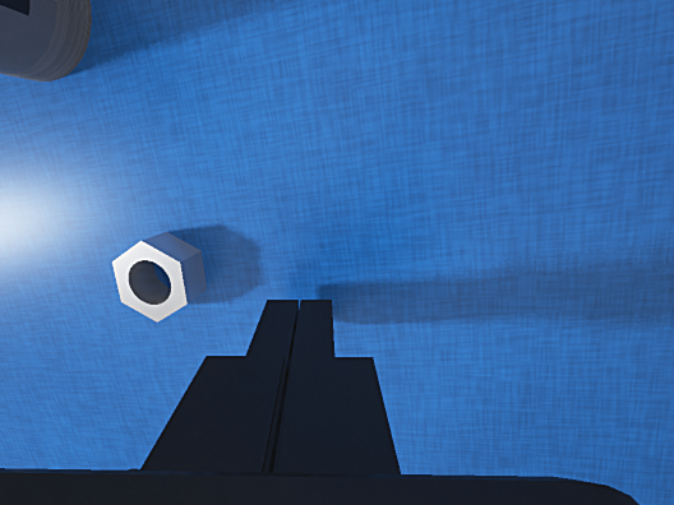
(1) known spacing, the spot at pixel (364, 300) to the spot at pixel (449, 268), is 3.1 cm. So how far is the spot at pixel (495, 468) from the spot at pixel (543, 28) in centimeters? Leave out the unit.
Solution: 14.9
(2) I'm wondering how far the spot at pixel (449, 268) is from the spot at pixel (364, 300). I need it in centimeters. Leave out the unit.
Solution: 3.1
